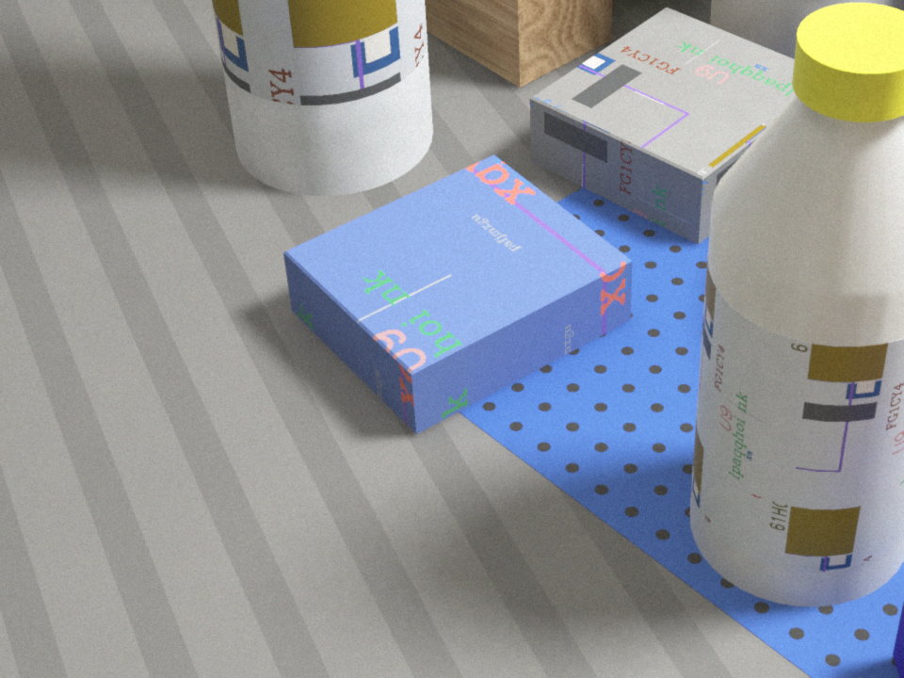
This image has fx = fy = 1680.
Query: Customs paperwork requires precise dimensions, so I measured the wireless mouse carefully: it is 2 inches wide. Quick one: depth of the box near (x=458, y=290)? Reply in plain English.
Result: 21.1 inches or so.
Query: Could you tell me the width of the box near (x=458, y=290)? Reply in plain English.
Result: Probably around 3.6 inches.
